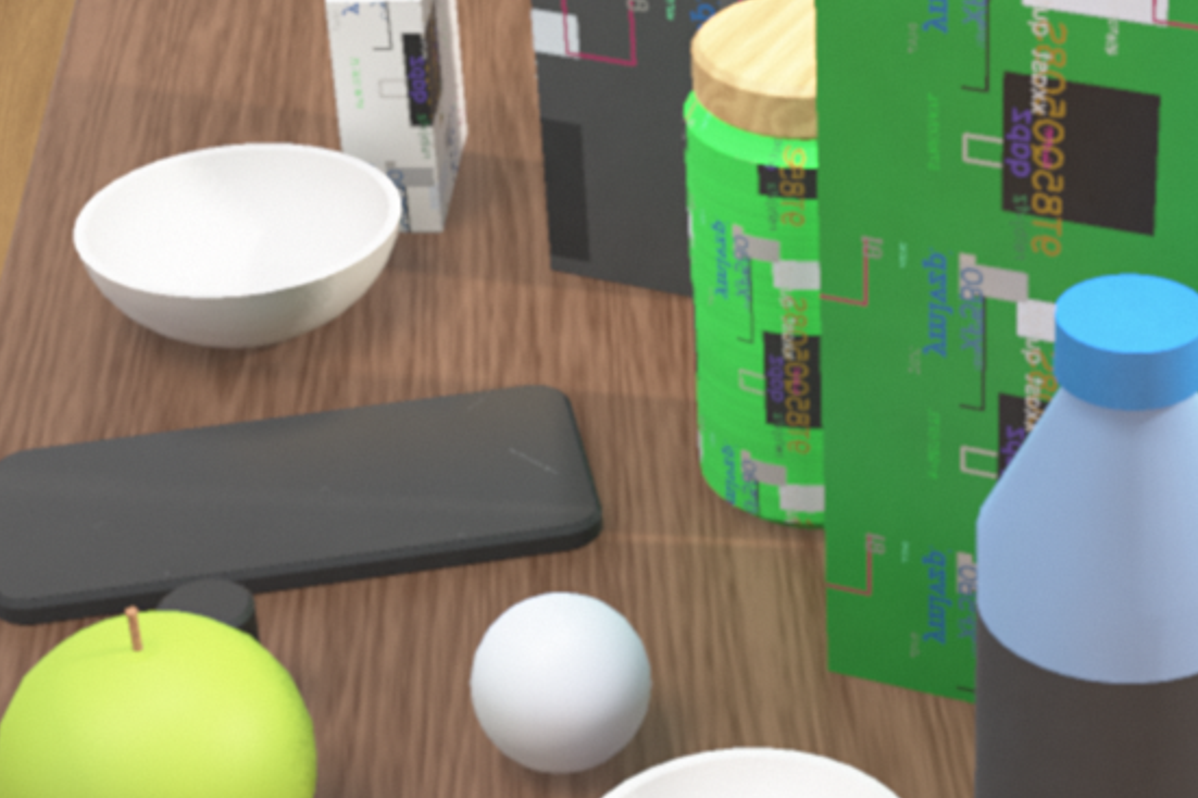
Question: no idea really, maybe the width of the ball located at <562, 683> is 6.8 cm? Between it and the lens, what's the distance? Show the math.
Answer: Real size ≈ 4.1 cm
Edge pixels: (472, 682), (649, 682)
Size in the image = 649 - 472 = 177 px
Focal length ≈ 3100 px
Distance = focal length · real size / size in the image = 3100 · 4.1 / 177 = 71.8 cm
